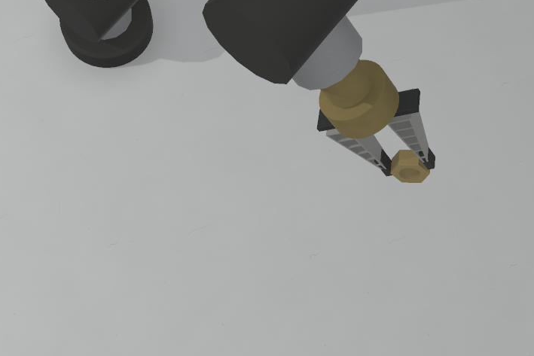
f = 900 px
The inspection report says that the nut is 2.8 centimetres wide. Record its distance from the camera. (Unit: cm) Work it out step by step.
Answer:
Actual size = 2.8 cm (as stated)
Endpoints: (394, 155), (421, 182)
Size in the image = √((421 − 394)² + (182 − 155)²) = 38 px
Depth = focal length × actual size / size in the image = 900 × 2.8 / 38 = 66.3 cm
